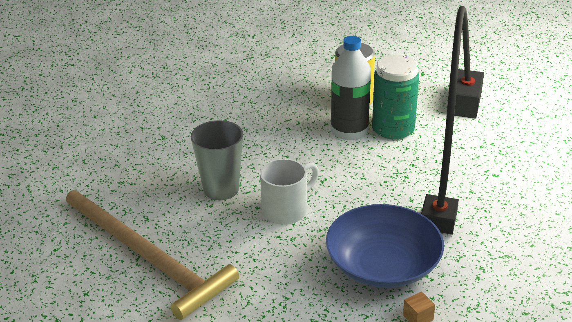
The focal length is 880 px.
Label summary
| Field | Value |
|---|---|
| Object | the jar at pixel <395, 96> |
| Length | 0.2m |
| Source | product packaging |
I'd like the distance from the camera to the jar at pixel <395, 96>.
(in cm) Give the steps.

Actual size ~ 20.0 cm (your figure)
Edge pixels: (393, 139), (397, 55)
Apparent size = sqrt((397 - 393)**2 + (139 - 55)**2) = 84 px
Depth = focal length * actual size / apparent size = 880 * 20.0 / 84 = 209.5 cm
